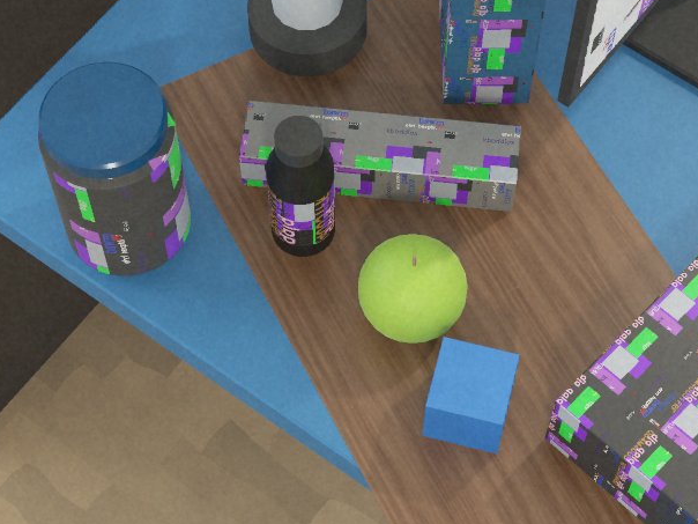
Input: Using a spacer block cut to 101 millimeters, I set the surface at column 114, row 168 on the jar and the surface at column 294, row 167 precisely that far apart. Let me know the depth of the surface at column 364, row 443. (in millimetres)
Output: 929
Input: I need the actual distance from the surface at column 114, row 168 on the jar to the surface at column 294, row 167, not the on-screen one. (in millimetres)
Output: 101
